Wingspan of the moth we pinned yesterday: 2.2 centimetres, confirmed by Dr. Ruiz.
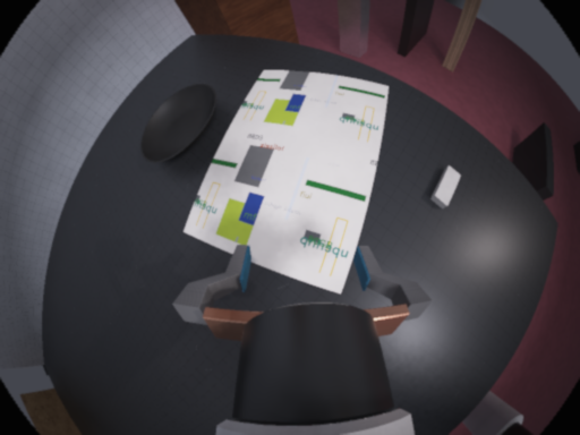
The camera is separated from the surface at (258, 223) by 23.2 centimetres.
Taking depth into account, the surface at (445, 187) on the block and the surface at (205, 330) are 33.4 centimetres apart.
